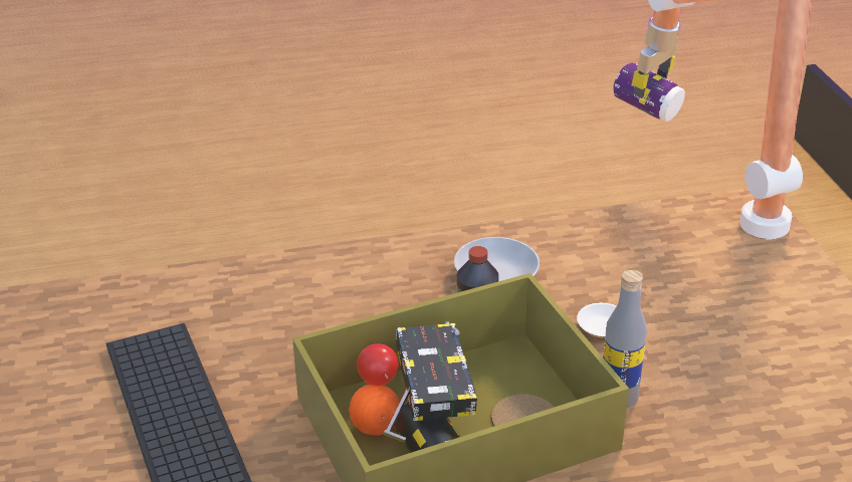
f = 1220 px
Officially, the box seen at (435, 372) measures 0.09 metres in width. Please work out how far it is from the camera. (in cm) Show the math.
True size = 9.0 cm (as stated)
Opposite edges: (404, 378), (466, 364)
Apparent size = sqrt((466 - 404)^2 + (378 - 364)^2) = 64 px
Depth = focal length * true size / apparent size = 1220 * 9.0 / 64 = 171.6 cm
